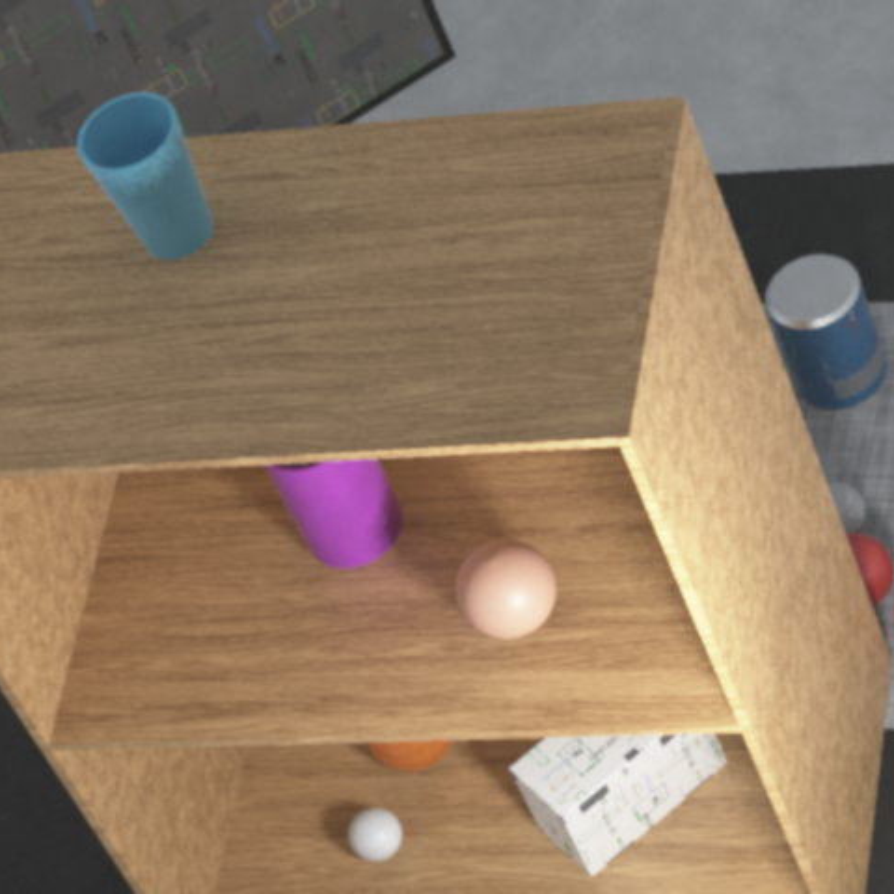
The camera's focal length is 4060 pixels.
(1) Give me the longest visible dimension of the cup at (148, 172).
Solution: Probably 0.4 feet.
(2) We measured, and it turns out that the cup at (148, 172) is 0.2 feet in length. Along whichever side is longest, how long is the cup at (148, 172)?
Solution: From what you told me, 0.2 feet.
